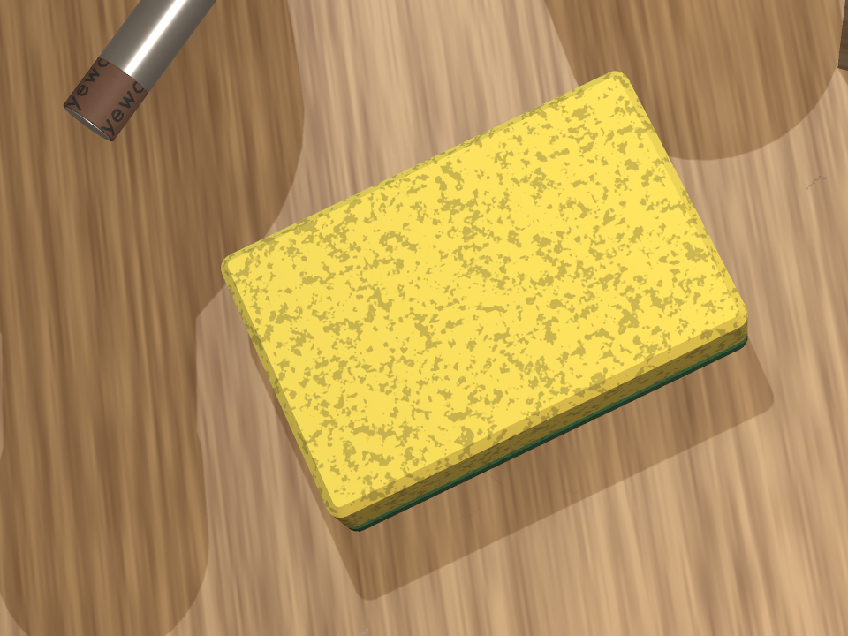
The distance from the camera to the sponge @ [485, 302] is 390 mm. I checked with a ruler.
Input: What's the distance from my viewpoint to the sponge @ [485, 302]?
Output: 390 mm.
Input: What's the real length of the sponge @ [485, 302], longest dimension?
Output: 82 mm.
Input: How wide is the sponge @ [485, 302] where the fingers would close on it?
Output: 56 mm.
